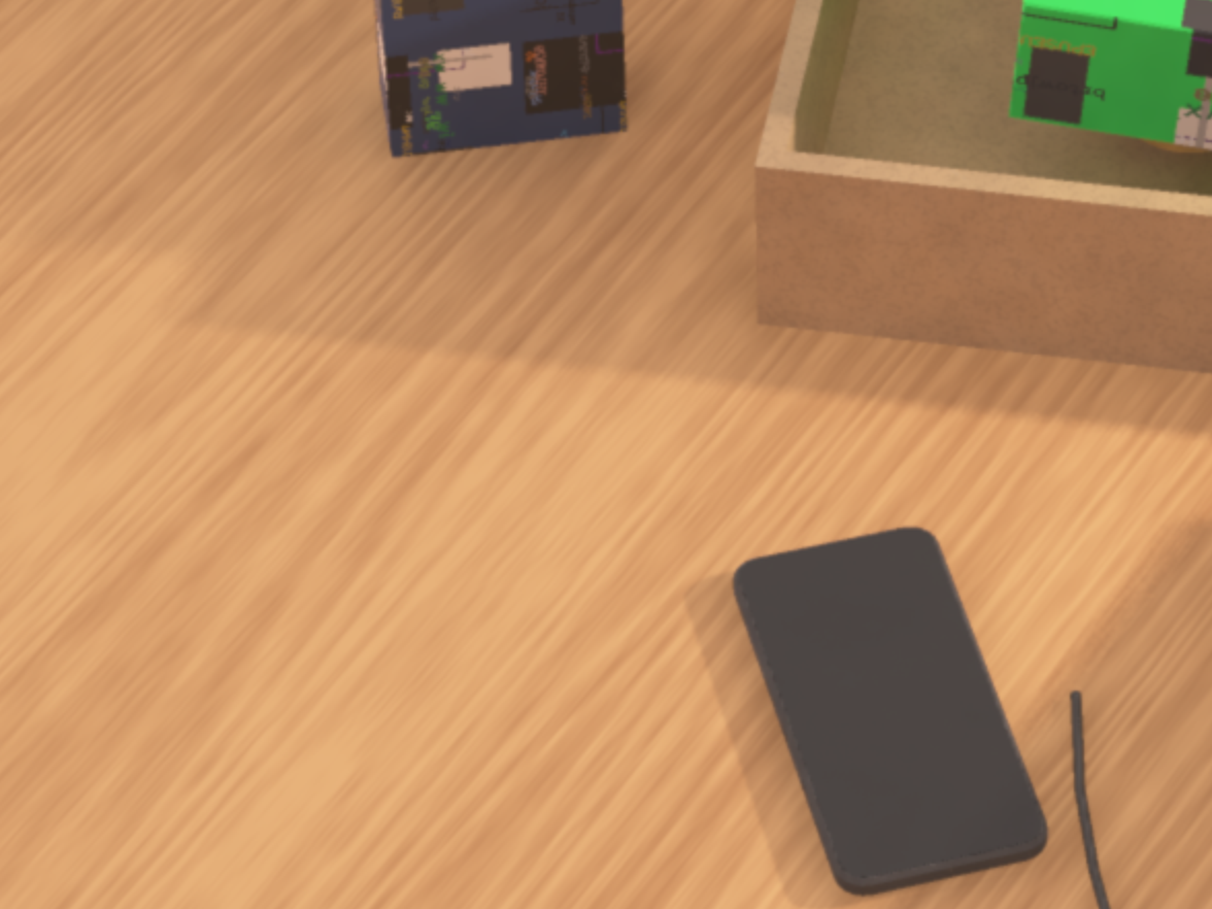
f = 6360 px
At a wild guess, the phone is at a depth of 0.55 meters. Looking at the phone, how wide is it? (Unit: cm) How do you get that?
Depth: about 204.1 cm
Opposite edges: (789, 745), (989, 674)
Apparent span = sqrt((989 - 789)^2 + (745 - 674)^2) = 212 px
Real span = depth * apparent span / focal length = 204.1 * 212 / 6360 = 6.8 cm
